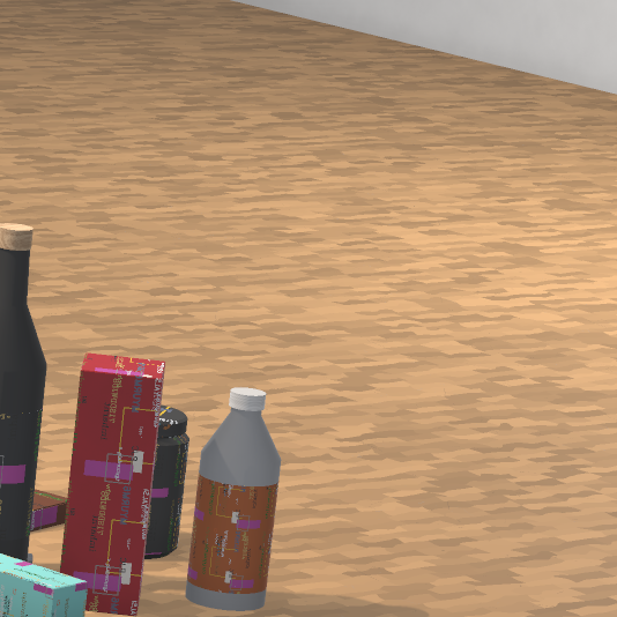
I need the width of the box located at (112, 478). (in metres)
0.07
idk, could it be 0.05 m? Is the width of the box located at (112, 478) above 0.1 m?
No
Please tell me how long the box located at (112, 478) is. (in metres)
0.21
